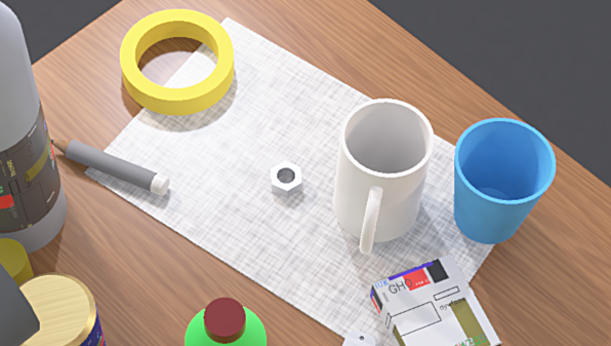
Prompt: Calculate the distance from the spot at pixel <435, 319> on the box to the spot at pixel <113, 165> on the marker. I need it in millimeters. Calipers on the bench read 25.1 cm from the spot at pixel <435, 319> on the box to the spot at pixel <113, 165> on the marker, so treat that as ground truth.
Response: I get 251 millimetres.

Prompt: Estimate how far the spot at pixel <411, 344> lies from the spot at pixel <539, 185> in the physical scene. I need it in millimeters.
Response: 140 millimetres

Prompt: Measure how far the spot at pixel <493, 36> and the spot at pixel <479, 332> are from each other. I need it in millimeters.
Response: Straight line: 990 millimetres.

